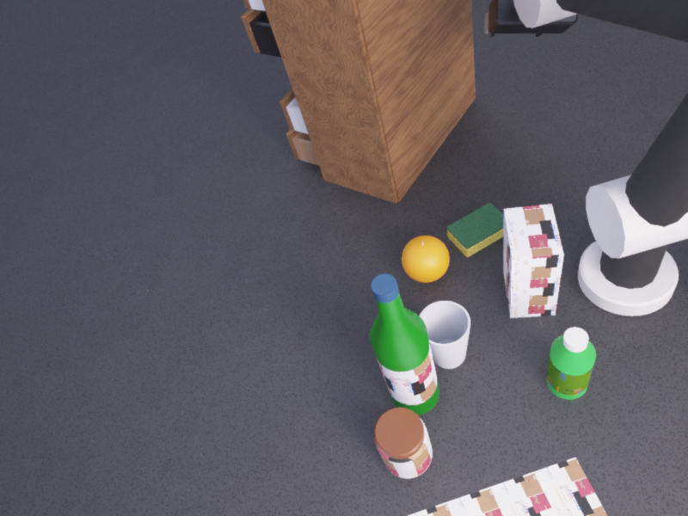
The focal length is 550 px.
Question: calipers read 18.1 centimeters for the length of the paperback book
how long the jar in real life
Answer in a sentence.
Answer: The longest visible dimension of the jar is 10.4 centimeters.

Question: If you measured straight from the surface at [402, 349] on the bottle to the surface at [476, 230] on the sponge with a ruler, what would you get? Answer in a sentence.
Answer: A straight line from the surface at [402, 349] on the bottle to the surface at [476, 230] on the sponge would be 38.5 centimeters long.

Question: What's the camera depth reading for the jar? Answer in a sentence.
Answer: In camera coordinates, the jar has a depth of 72.8 centimeters.

